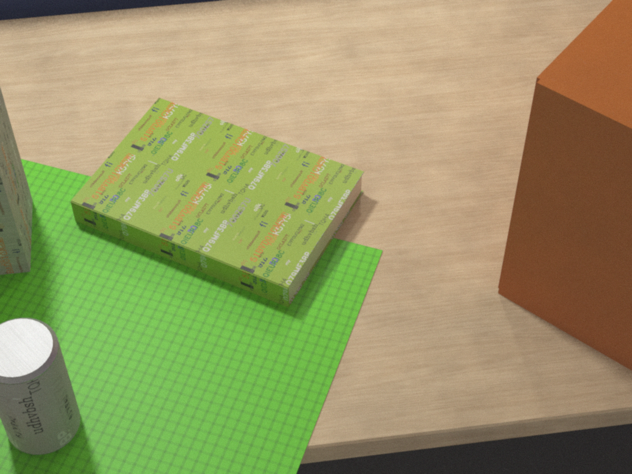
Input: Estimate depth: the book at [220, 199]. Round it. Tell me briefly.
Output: The depth of the book at [220, 199] is 47 in.
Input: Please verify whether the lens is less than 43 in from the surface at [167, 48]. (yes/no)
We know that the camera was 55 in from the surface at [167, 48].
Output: No
